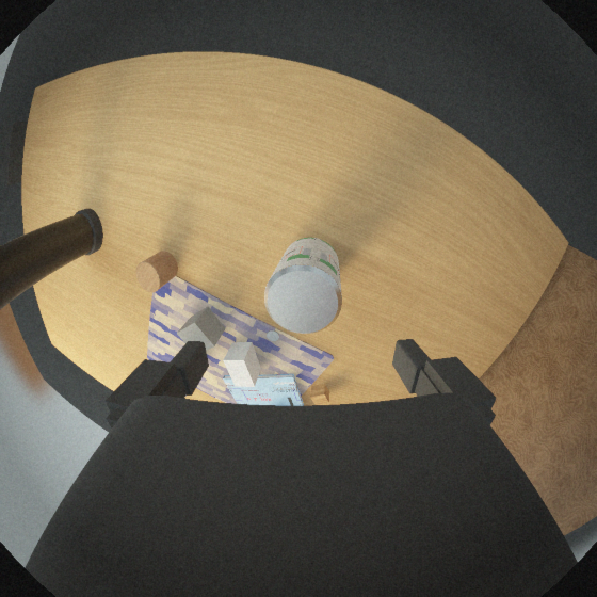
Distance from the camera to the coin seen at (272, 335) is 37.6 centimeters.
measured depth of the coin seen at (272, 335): 37.6 centimeters
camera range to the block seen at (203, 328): 33.6 centimeters
